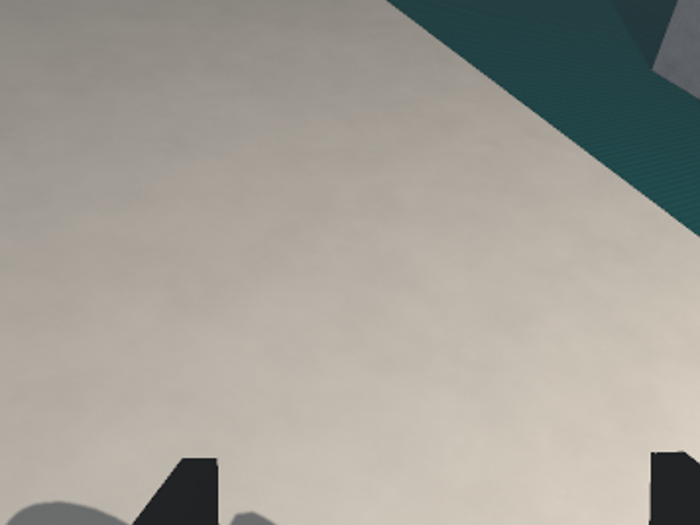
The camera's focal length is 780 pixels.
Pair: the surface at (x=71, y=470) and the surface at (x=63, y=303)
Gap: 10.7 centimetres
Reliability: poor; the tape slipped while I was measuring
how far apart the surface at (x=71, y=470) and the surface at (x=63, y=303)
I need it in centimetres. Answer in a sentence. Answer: A string stretched from the surface at (x=71, y=470) to the surface at (x=63, y=303) would measure 15.1 centimetres.
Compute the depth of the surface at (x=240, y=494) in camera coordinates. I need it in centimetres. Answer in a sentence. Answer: The surface at (x=240, y=494) has a depth from the camera of 48.5 centimetres.
